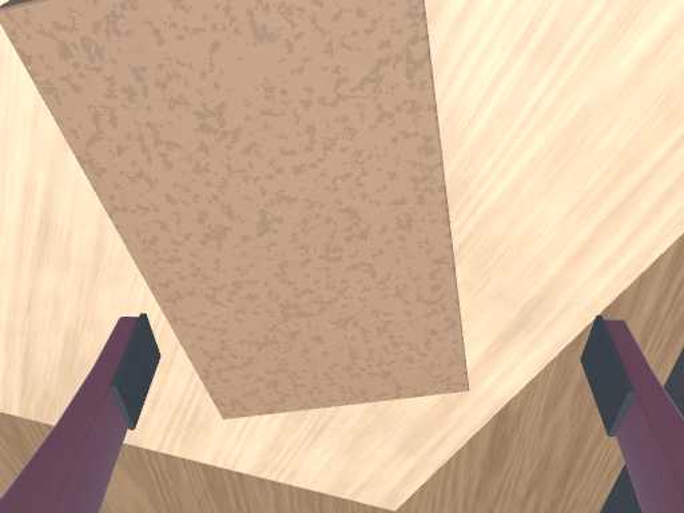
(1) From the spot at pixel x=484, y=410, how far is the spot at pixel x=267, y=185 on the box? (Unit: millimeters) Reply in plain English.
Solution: Taking depth into account, the spot at pixel x=267, y=185 on the box and the spot at pixel x=484, y=410 are 281 mm apart.
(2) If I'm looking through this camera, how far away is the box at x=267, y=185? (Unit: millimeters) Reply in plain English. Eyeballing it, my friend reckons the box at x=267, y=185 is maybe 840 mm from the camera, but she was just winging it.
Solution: The camera sees the box at x=267, y=185 at a depth of 209 mm.
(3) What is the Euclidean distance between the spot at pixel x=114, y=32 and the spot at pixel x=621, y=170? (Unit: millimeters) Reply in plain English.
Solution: The Euclidean distance from the spot at pixel x=114, y=32 to the spot at pixel x=621, y=170 measures 242 mm.
